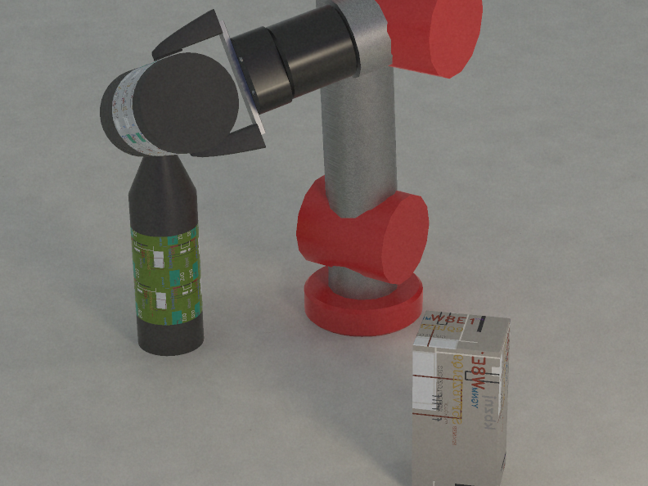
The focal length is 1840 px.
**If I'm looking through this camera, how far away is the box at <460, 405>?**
1.78m

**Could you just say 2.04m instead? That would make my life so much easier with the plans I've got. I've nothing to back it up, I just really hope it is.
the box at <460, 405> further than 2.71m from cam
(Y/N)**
N

